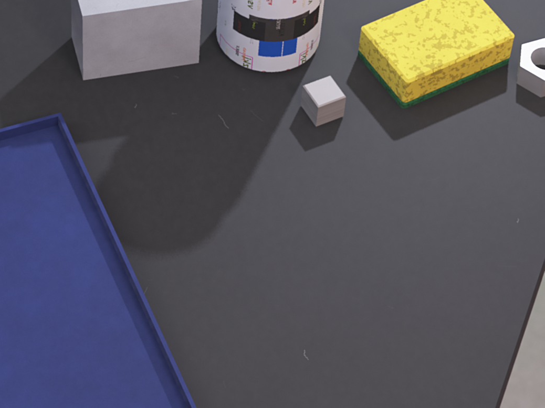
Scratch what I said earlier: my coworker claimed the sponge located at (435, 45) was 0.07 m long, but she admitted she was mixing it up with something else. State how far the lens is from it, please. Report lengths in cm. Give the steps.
Physical span ≈ 10.6 cm
Opposite edges: (371, 72), (498, 17)
Span in the image = √((498 − 371)² + (72 − 17)²) = 138 px
Focal length ≈ 2170 px
Distance from the camera = focal length × physical span ÷ span in the image = 2170 × 10.6 ÷ 138 = 166.7 cm
